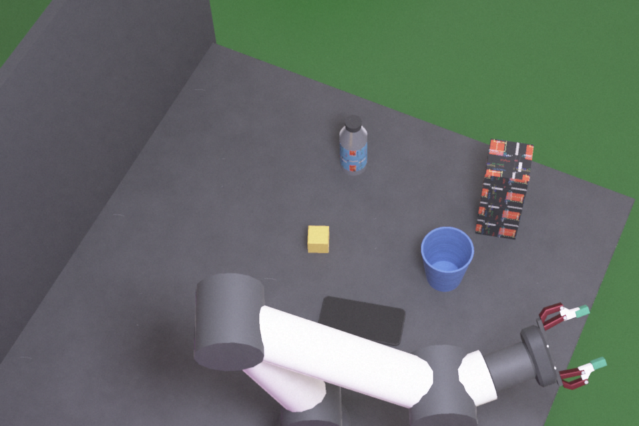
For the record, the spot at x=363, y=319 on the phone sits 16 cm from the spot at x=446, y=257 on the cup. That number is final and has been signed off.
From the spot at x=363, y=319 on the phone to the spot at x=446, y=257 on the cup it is 16 cm.
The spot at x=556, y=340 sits 172 cm from the camera.
